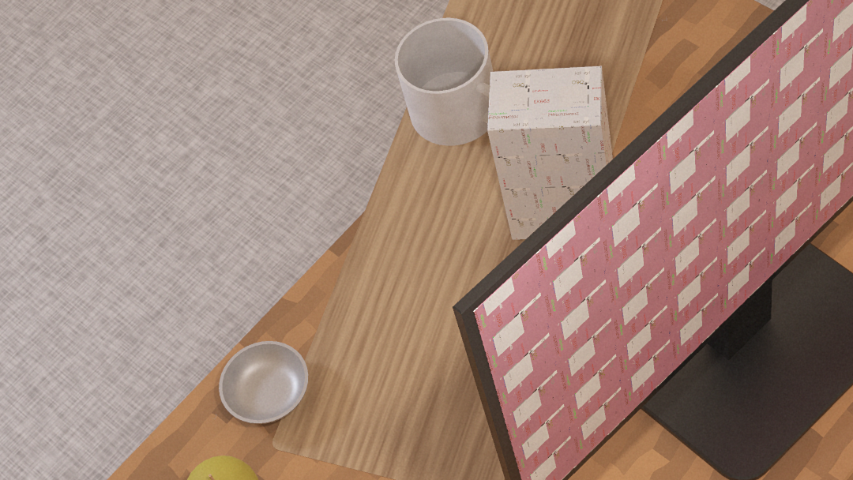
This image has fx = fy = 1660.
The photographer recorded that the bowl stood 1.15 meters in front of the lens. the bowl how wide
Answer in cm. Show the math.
Depth ≈ 115.0 cm (as stated)
Edges: (219, 382), (307, 382)
Size in the image = 307 − 219 = 88 px
Real size = depth × size in the image ÷ focal length = 115.0 × 88 ÷ 1660 = 6.1 cm
